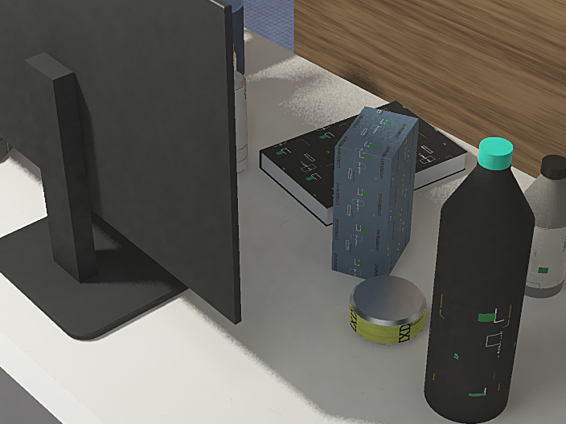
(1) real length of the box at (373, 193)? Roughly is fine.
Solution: The true length of the box at (373, 193), not its pixel size, is 0.2 m.
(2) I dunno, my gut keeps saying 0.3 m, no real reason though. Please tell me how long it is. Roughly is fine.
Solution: The overall length of the box at (373, 193) works out to 0.2 m.
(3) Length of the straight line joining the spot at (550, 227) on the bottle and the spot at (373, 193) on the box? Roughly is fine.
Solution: The spot at (550, 227) on the bottle and the spot at (373, 193) on the box are 0.2 m apart.
